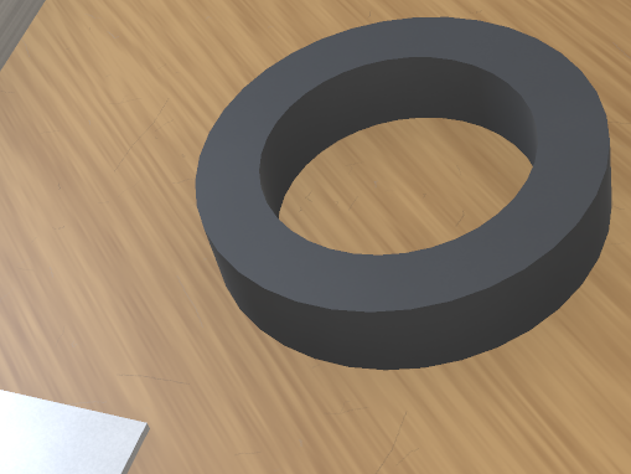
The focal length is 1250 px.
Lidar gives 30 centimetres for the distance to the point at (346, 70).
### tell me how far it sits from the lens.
30 centimetres

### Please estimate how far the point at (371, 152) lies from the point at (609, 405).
9 centimetres

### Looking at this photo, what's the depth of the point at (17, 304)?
30 centimetres

